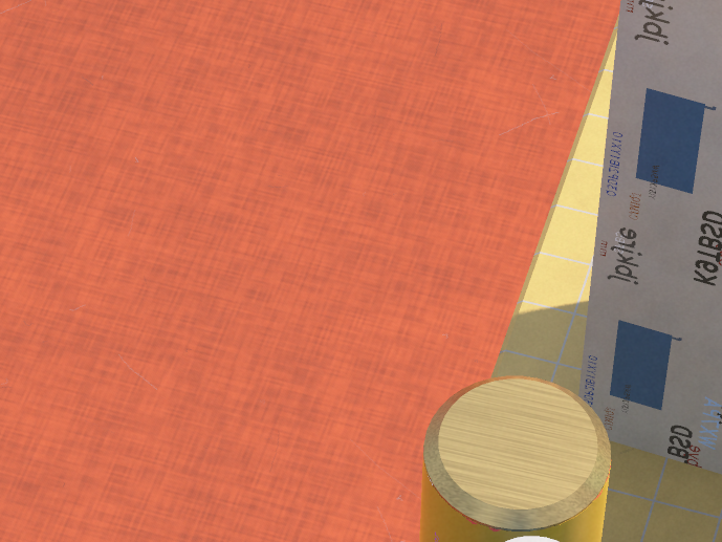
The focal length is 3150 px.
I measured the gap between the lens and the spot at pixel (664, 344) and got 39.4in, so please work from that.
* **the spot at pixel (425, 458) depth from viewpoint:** 35in
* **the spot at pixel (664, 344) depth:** 39.4in
